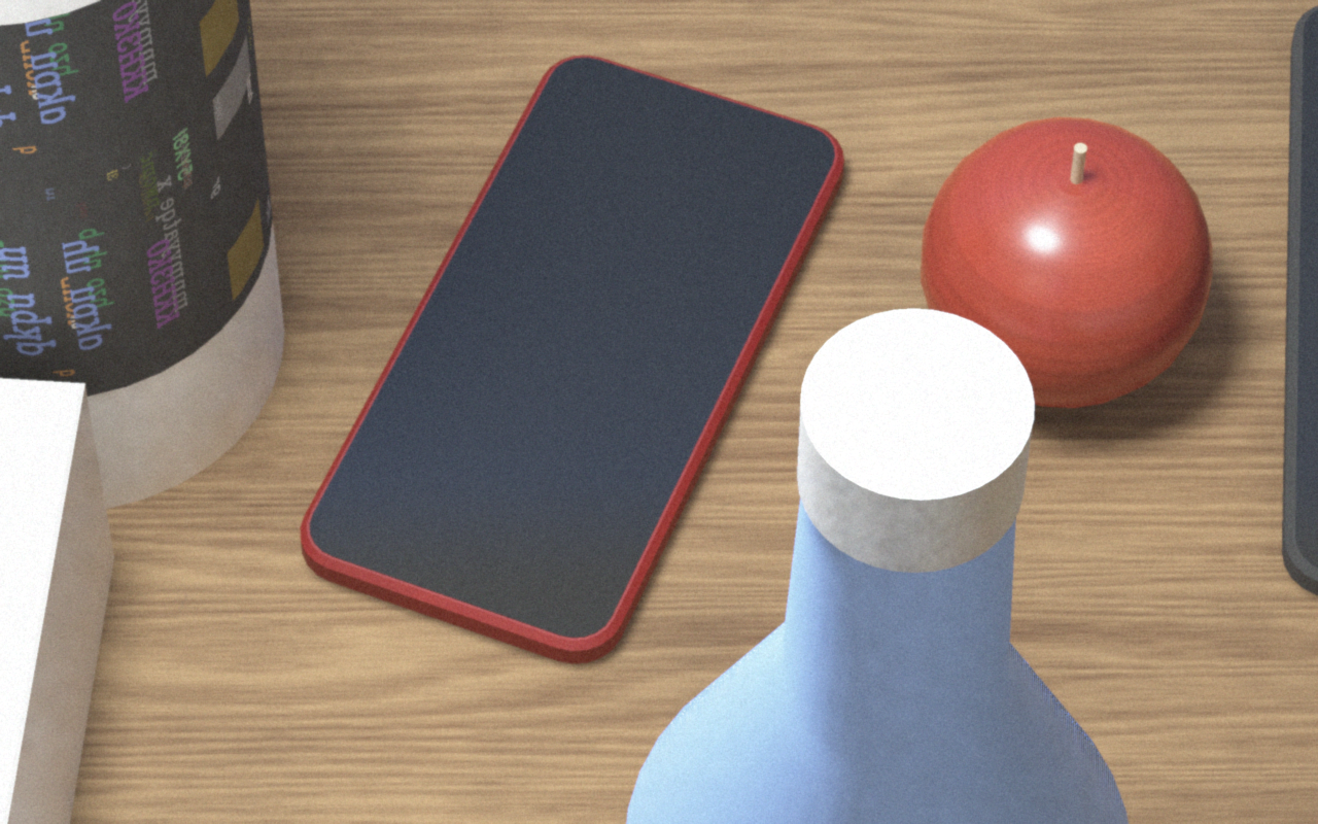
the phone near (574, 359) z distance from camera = 0.95 meters.
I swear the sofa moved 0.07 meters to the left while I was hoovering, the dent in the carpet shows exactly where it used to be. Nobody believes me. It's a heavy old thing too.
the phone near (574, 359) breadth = 0.07 meters.
